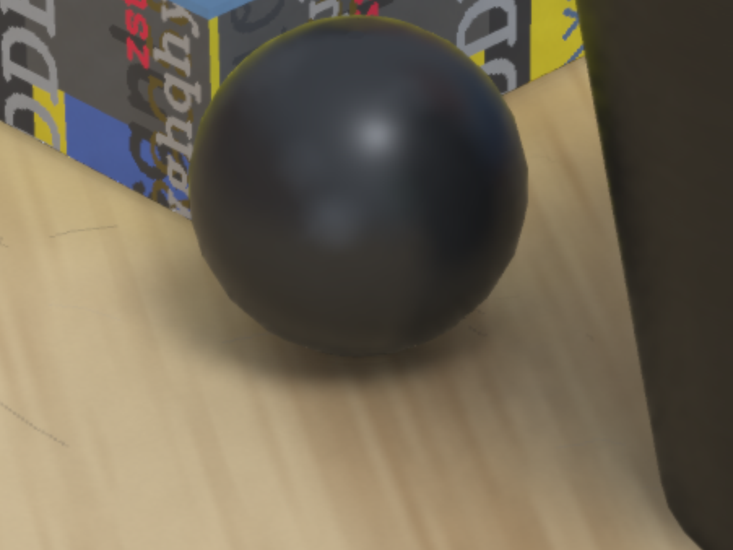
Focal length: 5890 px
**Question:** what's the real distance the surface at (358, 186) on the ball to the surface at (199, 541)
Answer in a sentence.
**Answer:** They're about 43 mm apart.

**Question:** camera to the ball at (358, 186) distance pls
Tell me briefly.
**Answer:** 648 mm or so.

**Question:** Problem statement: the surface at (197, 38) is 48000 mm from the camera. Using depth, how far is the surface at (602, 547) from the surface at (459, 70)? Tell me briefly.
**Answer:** roughly 58 mm

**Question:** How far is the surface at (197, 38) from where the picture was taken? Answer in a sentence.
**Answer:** About 684 mm, going by the photo. Is 48000 mm a typo?

